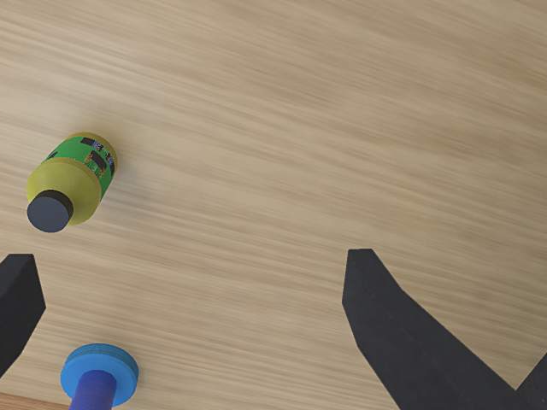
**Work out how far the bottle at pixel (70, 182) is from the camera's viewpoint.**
Its depth is about 34.3 cm.

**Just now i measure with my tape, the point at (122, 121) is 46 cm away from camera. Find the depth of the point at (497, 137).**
The depth is 51.4 cm.

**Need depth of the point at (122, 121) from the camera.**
46 cm from the camera.

